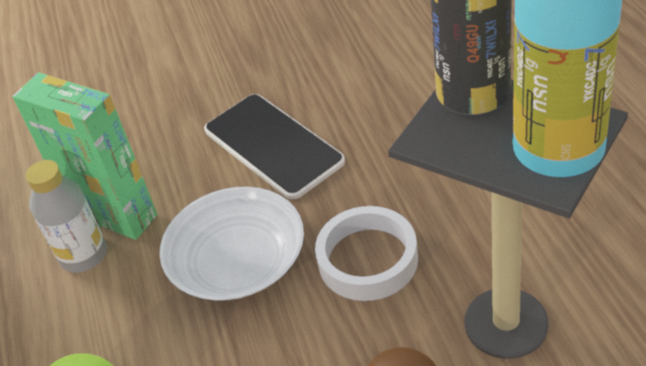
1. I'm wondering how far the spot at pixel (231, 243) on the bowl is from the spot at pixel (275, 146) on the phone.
Roughly 5.2 inches in a straight line.
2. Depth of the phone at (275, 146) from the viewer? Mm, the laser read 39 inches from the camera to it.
Based on your figure, 39 inches.
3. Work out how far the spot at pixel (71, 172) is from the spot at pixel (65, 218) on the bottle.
Straight line: 2.3 inches.
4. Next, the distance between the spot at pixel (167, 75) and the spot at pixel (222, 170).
7.2 inches
